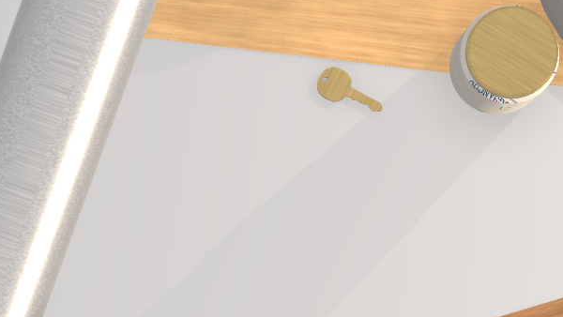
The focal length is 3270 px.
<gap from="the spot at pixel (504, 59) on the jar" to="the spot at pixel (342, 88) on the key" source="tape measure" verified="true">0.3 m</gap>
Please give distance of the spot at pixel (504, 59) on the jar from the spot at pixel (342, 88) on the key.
0.3 m

